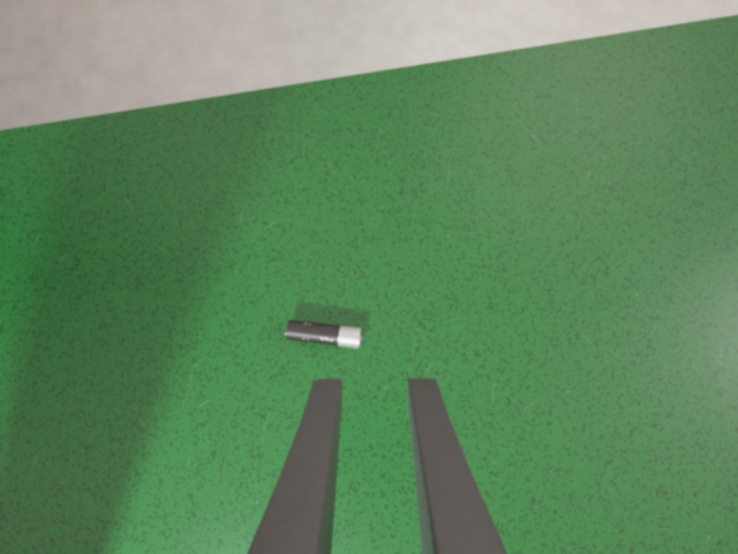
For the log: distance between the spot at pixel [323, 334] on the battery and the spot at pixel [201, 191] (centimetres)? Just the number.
19.2
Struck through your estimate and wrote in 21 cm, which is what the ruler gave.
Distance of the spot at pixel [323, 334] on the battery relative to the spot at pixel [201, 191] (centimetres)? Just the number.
21
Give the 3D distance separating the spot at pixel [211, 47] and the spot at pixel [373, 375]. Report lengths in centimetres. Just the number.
126.9
